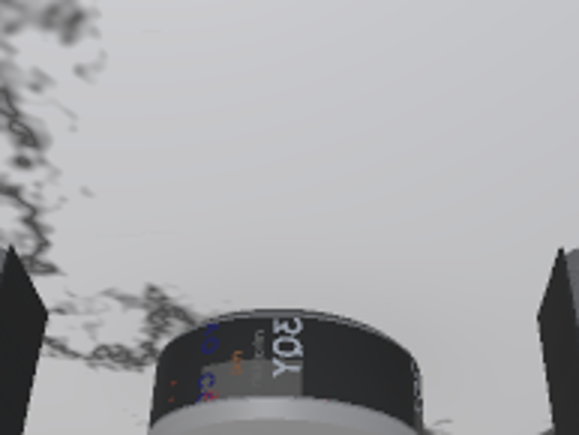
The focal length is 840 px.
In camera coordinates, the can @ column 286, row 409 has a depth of 22.1 cm.
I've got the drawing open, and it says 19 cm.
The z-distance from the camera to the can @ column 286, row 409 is 19 cm.
